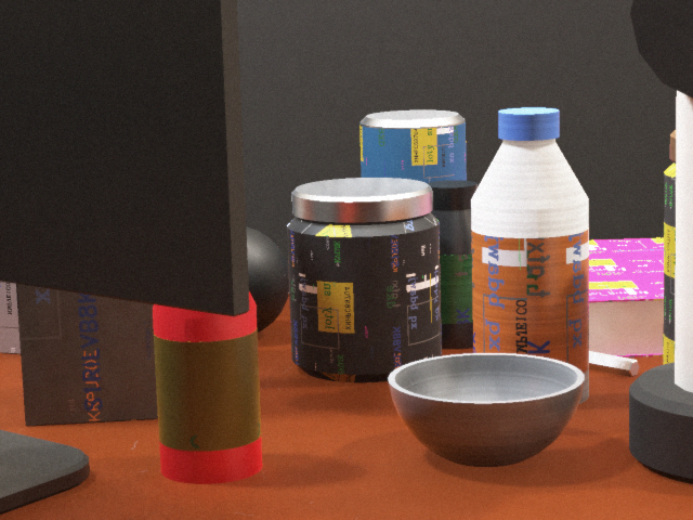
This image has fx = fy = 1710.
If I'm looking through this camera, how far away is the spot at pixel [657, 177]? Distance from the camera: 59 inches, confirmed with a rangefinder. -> 59 inches
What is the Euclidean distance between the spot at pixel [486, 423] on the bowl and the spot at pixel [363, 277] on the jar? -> about 7.1 inches
